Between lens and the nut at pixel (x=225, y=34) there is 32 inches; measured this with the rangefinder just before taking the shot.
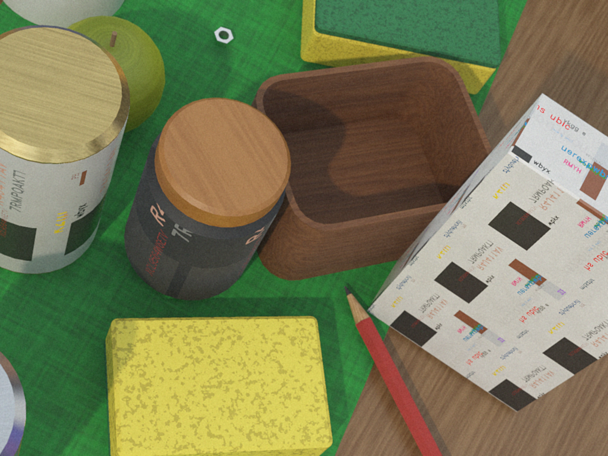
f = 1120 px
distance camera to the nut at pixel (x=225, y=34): 32 inches.
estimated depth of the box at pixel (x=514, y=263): 25 inches.
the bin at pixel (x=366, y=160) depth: 31 inches.
